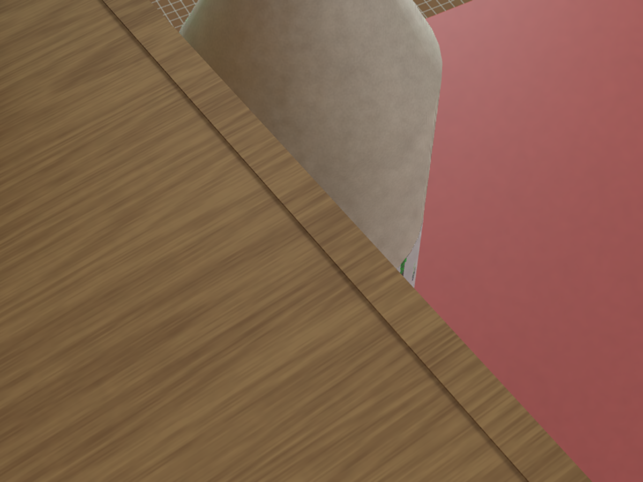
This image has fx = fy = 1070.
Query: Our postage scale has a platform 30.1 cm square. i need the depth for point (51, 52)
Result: Maybe 24.6 cm.
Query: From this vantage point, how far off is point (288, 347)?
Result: It's roughly 20.3 cm from the lens.
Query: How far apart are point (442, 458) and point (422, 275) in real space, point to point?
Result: 38.7 cm or so.
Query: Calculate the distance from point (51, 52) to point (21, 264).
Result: Roughly 5.8 cm in a straight line.
